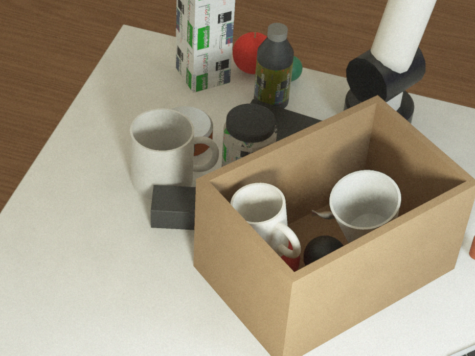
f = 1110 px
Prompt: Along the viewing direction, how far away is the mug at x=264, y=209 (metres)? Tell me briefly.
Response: The camera sees the mug at x=264, y=209 at a depth of 1.45 m.

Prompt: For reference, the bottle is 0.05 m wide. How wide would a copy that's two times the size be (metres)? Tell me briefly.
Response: It works out to 0.1 m.

